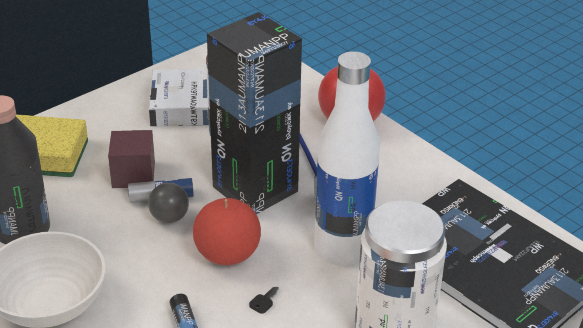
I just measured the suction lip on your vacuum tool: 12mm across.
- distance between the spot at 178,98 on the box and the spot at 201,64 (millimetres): 120
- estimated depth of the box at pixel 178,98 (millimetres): 1278
